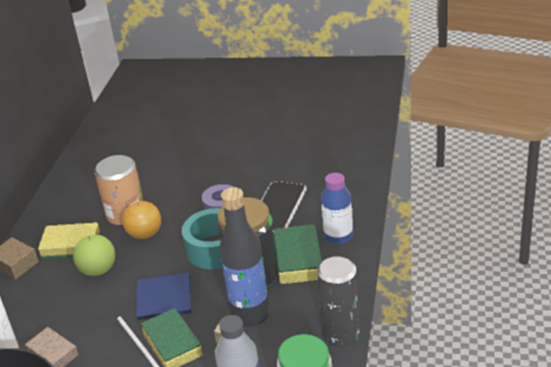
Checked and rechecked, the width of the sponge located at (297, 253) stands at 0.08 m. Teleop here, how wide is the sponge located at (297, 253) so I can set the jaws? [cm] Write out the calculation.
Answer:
Physical size ≈ 8.0 cm (your figure)
Answer: 8.0 cm
